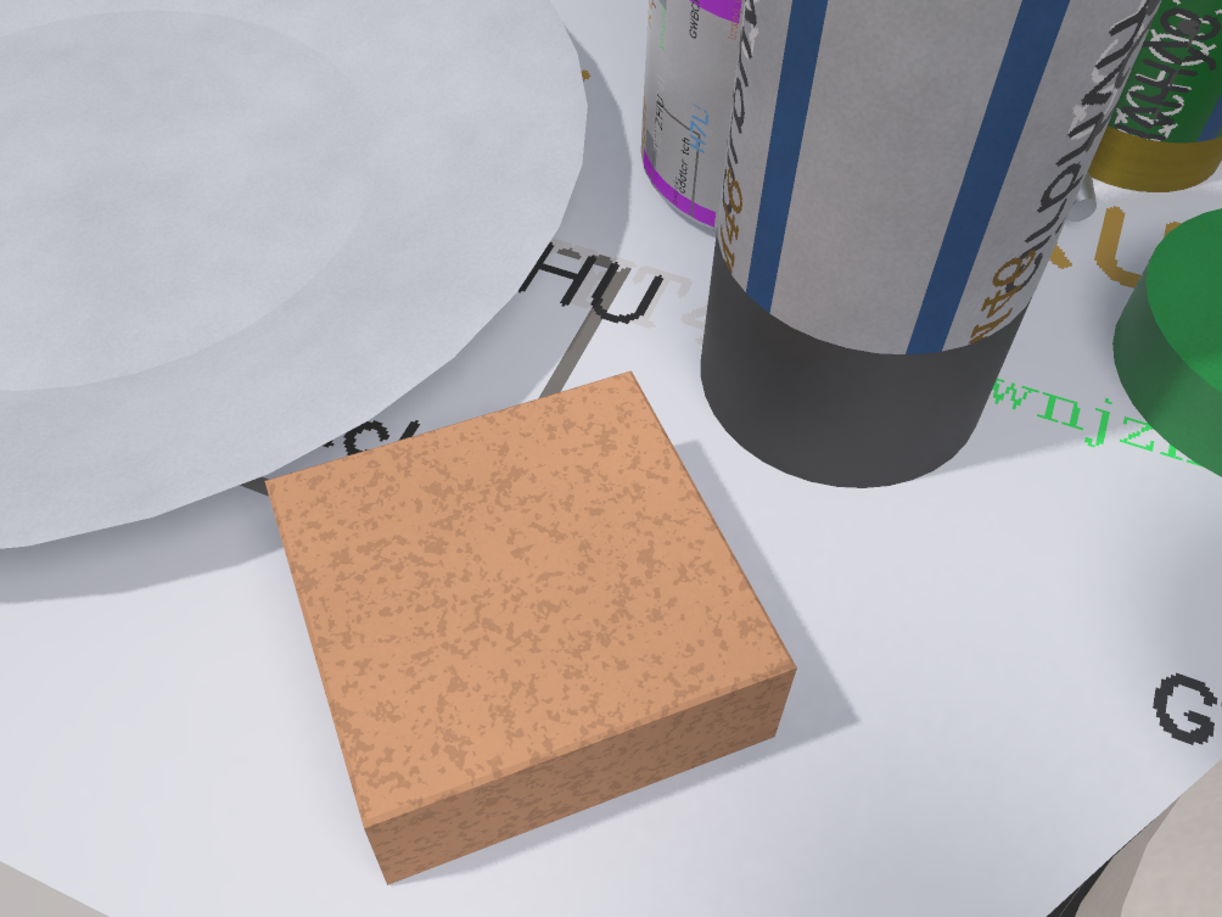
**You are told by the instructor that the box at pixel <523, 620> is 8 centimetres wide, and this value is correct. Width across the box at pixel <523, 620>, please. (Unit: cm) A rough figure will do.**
8 centimetres

